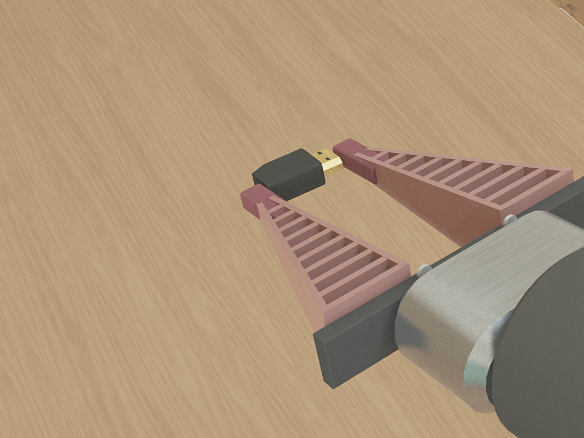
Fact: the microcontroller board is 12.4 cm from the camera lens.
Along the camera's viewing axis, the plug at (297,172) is 36.7 cm out.
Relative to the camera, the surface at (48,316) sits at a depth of 76 cm.
